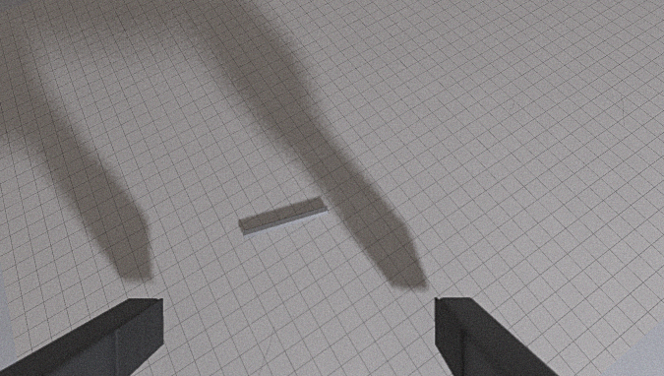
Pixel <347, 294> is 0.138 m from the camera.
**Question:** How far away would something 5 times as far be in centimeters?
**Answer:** 69

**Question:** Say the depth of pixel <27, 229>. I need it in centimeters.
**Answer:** 15.6

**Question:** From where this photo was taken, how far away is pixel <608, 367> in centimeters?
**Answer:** 12.4

